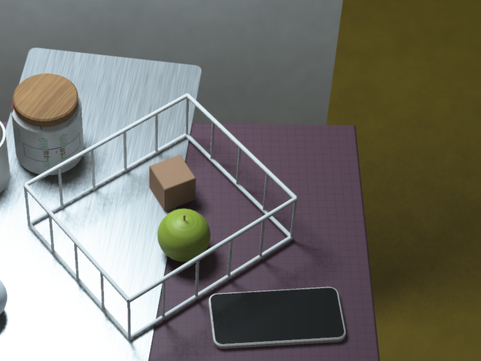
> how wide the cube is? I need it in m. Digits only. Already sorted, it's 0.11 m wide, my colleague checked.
0.11
